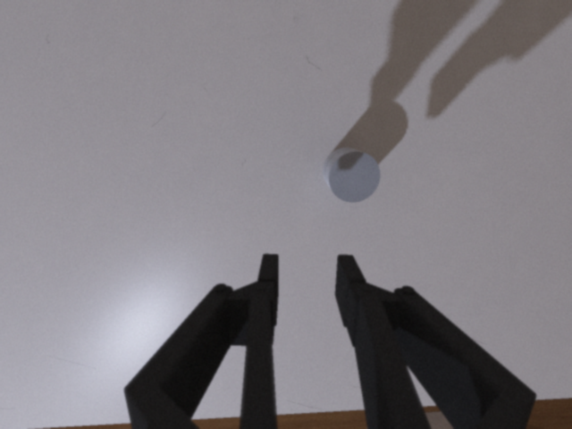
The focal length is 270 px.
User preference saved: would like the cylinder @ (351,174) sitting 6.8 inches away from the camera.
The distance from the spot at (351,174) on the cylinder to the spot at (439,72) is 3.7 inches.
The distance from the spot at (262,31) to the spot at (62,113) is 6 inches.
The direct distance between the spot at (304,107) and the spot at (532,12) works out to 6.2 inches.
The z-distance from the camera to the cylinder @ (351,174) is 7 inches.
